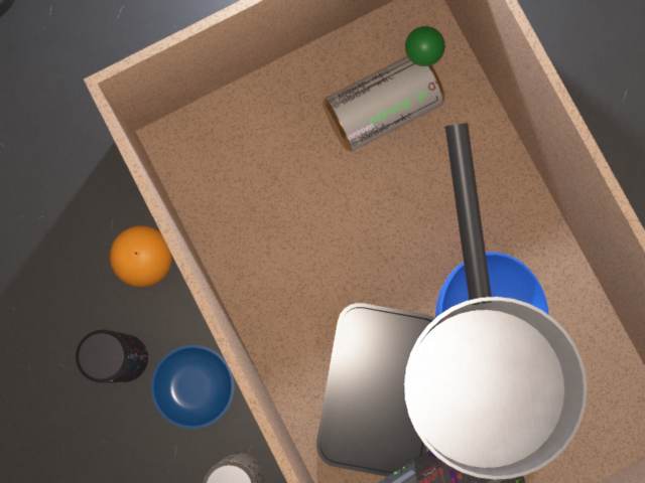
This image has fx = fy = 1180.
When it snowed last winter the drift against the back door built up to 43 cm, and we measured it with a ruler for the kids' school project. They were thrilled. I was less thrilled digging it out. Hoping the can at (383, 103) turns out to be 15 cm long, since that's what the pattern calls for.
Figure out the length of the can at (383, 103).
12.6 cm
